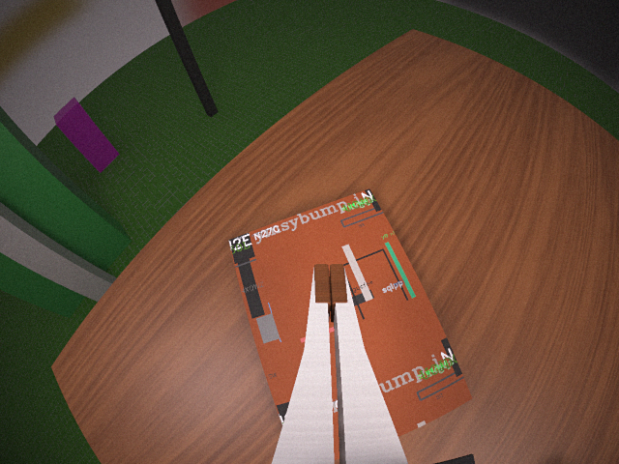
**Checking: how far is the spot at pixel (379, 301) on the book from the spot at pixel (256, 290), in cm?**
11.6 centimetres

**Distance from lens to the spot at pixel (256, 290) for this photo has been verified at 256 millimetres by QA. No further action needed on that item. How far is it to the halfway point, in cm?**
12.8 centimetres

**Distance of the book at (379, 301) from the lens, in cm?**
23.8 centimetres

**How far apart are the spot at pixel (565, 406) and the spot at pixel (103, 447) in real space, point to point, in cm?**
51.8 centimetres

